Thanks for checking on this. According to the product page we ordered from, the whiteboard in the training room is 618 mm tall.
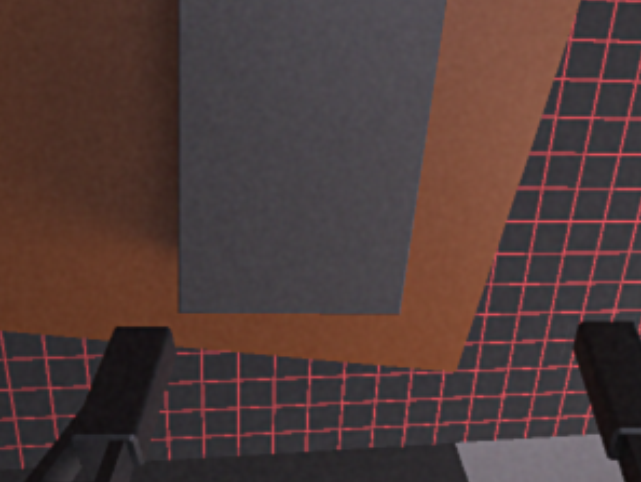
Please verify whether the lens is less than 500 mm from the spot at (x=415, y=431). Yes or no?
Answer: Yes.
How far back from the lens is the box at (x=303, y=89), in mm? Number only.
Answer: 264
